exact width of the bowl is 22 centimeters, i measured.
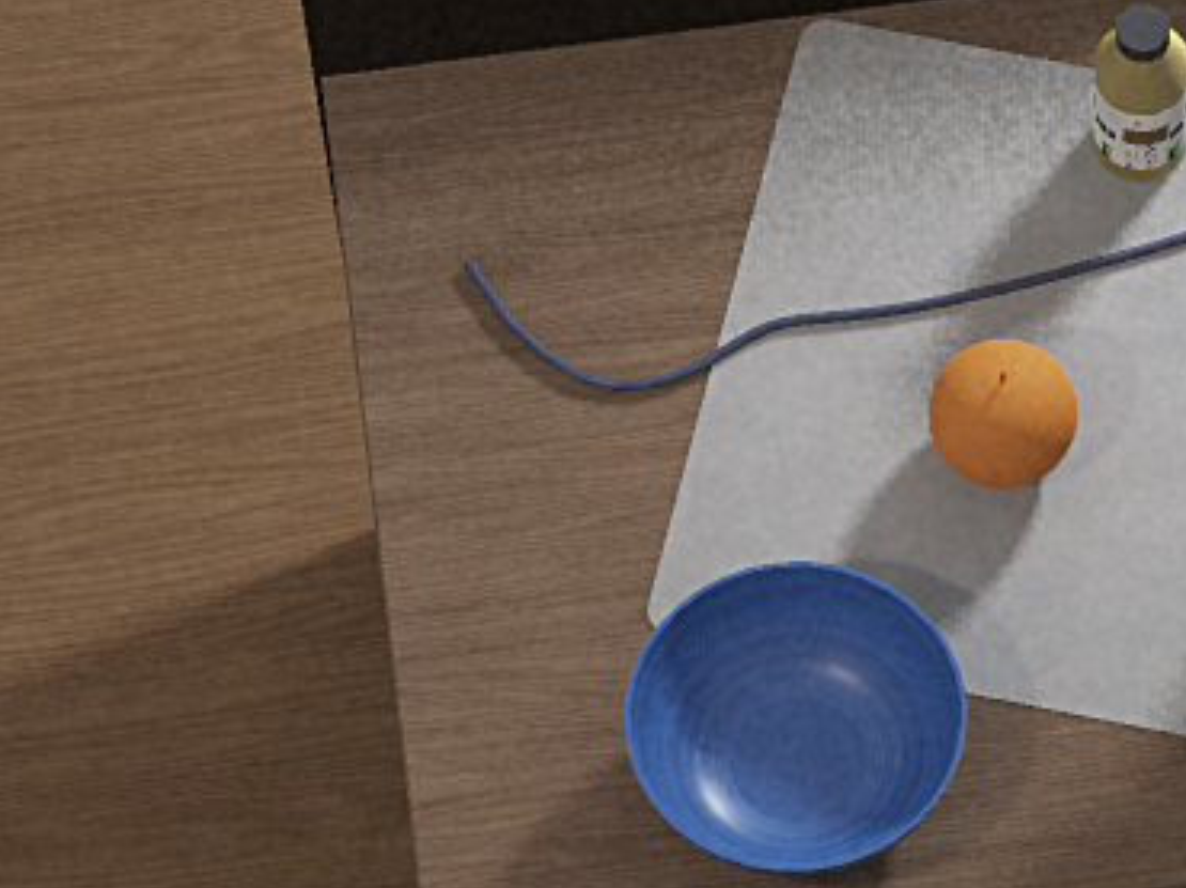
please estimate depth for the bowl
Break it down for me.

True size = 22.0 cm, as given
Endpoints: (626, 718), (966, 718)
Size in the image = 966 - 626 = 340 px
Focal length ≈ 7910 px
Depth = focal length · true size / size in the image = 7910 · 22.0 / 340 = 511.8 cm
